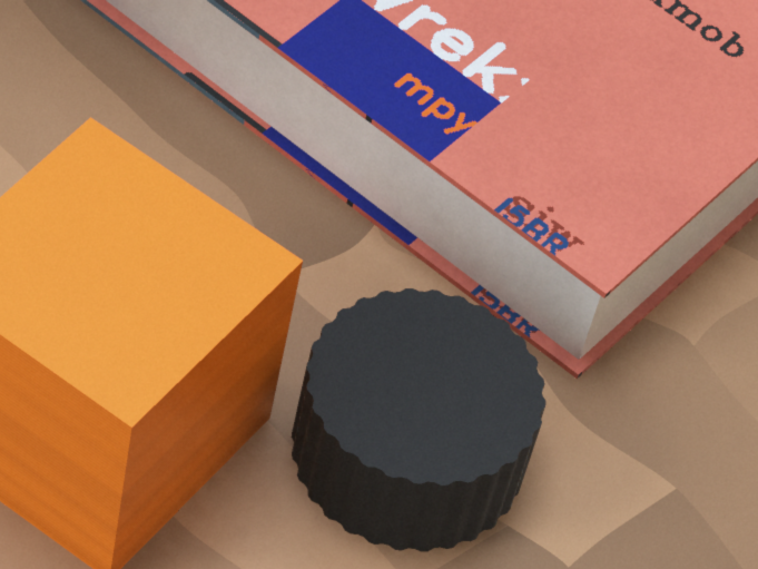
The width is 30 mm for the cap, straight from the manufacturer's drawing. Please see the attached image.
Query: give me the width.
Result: 30 mm.
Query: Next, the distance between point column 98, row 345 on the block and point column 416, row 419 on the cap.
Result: About 46 mm.
